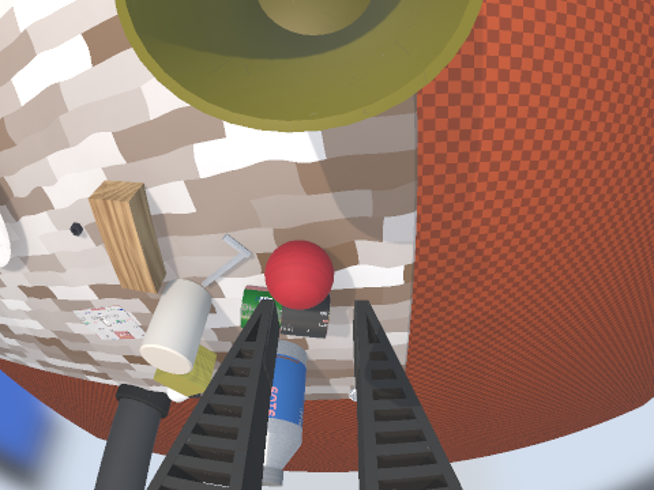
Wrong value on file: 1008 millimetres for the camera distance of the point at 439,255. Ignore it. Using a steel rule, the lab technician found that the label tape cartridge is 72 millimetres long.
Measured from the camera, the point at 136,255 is 198 millimetres away.
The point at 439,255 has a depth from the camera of 1074 millimetres.
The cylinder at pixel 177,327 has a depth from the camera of 211 millimetres.
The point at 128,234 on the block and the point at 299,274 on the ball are 113 millimetres apart.
